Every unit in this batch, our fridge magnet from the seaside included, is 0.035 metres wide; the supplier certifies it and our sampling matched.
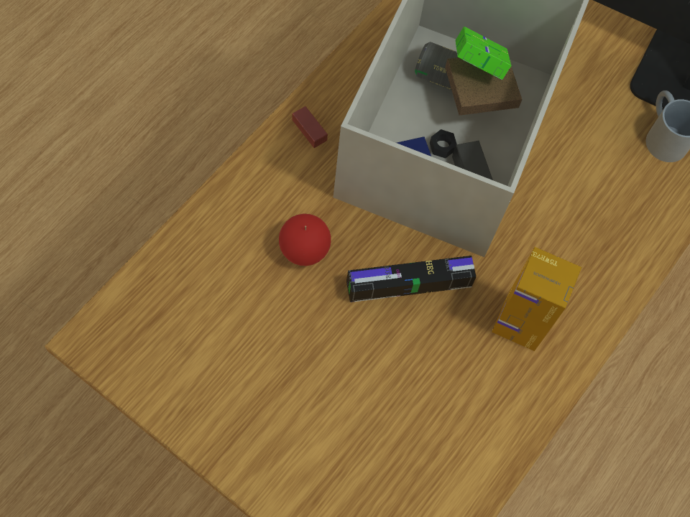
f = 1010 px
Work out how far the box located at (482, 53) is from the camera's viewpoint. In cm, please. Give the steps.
Actual size ≈ 9.8 cm
Endpoints: (456, 39), (510, 67)
Apparent size = √((510 − 456)² + (67 − 39)²) = 61 px
Distance = focal length × actual size ÷ apparent size = 1010 × 9.8 ÷ 61 = 162.3 cm
